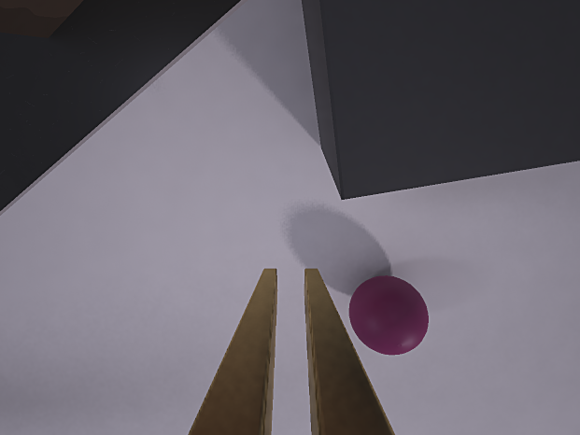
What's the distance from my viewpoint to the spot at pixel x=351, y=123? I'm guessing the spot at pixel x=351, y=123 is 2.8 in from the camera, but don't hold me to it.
Its depth is about 3 in.

